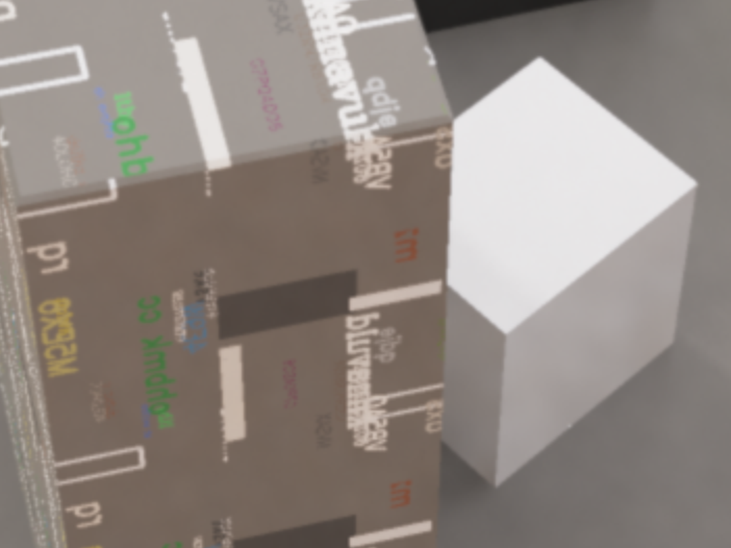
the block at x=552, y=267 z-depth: 648mm
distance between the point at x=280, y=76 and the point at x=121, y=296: 37mm
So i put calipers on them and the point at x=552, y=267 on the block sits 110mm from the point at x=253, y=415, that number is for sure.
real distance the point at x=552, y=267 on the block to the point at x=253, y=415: 110mm
